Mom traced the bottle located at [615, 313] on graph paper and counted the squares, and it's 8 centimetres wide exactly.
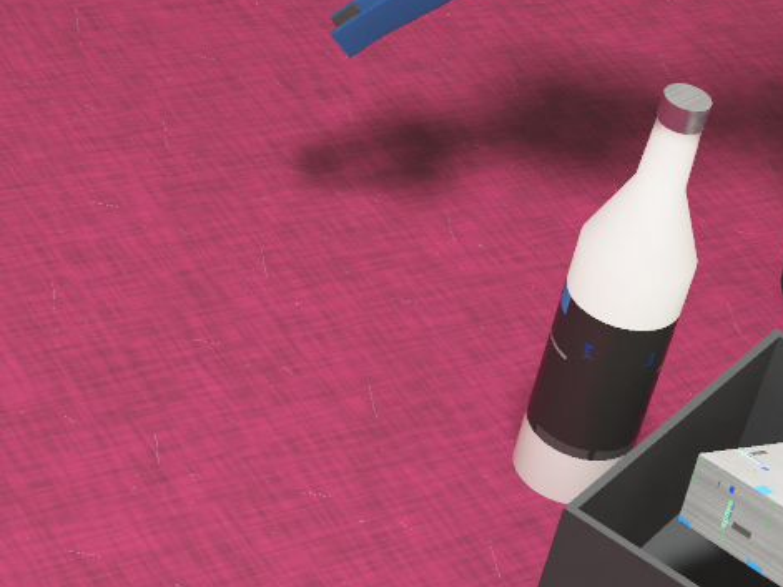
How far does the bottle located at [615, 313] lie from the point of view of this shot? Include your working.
True span ≈ 8.0 cm (given)
Edges: (568, 274), (680, 311)
Span in pixels = √((680 − 568)² + (311 − 274)²) = 118 px
Focal length ≈ 2370 px
Depth = focal length × true span ÷ span in pixels = 2370 × 8.0 ÷ 118 = 160.7 cm
